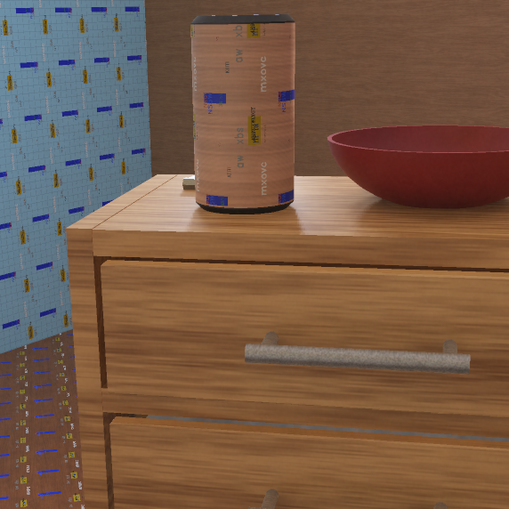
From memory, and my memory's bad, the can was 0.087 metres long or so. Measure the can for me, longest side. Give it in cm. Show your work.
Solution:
Depth ≈ 61.3 cm
Edge pixels: (242, 15), (246, 214)
Size in pixels = √((246 - 242)² + (214 - 15)²) = 199 px
Focal length ≈ 990 px
Actual size = depth × size in pixels / focal length = 61.3 × 199 / 990 = 12.3 cm
